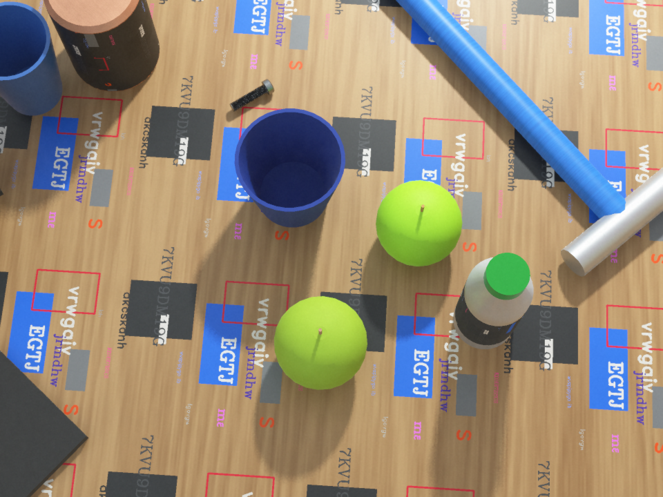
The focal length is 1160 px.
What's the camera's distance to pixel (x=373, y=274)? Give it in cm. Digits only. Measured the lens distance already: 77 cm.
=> 77
